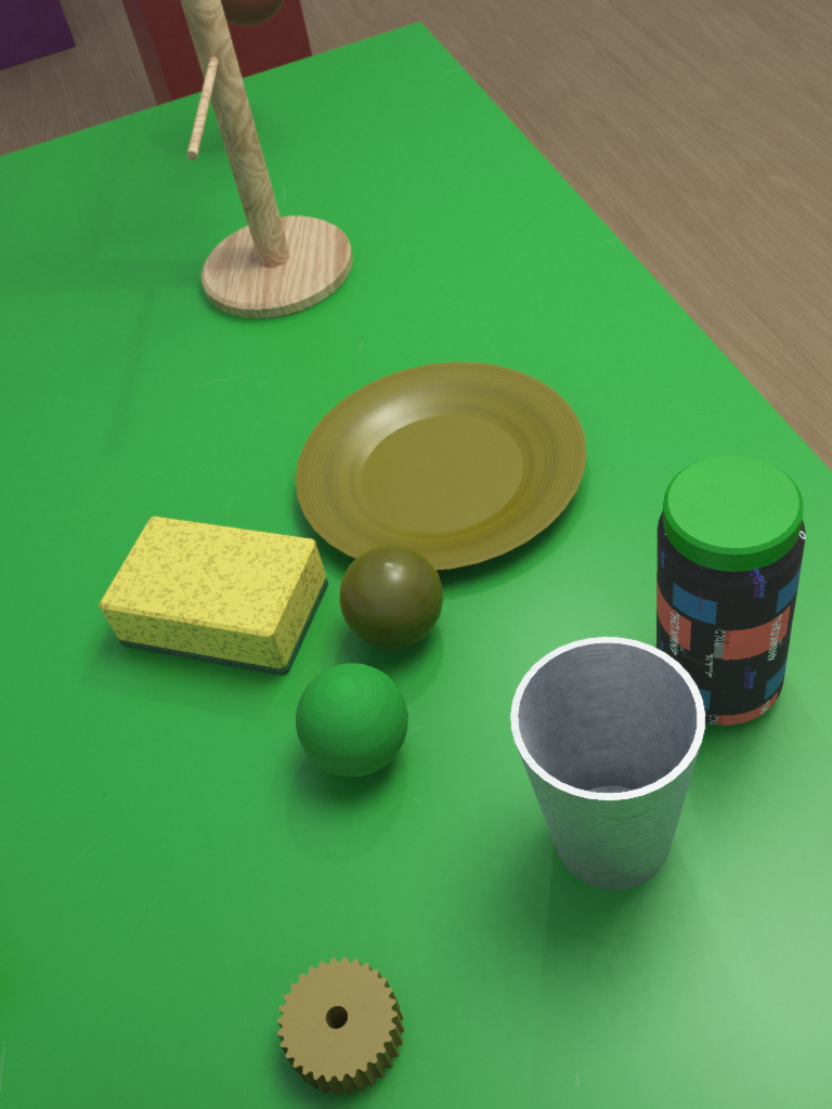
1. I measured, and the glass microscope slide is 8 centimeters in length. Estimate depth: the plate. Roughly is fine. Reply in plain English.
I'd estimate 73 centimeters.
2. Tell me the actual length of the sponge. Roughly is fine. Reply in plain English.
Maybe 11 centimeters.
